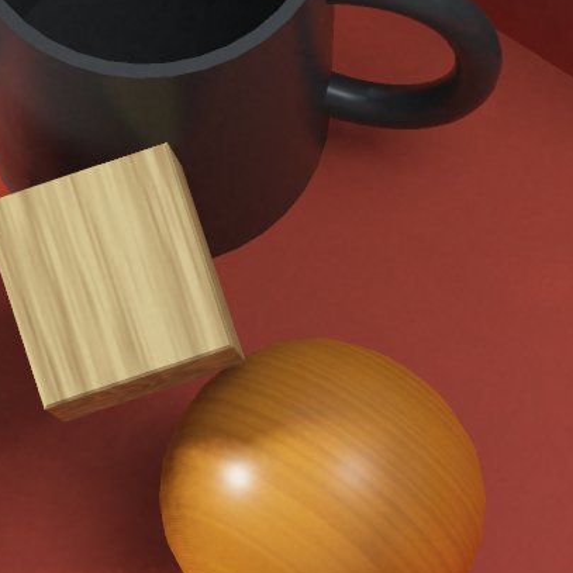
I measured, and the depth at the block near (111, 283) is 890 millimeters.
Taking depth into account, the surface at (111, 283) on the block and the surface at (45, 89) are 48 millimeters apart.
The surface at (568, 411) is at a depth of 981 millimeters.
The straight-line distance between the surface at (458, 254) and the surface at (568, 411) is 44 millimeters.
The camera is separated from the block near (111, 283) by 890 millimeters.
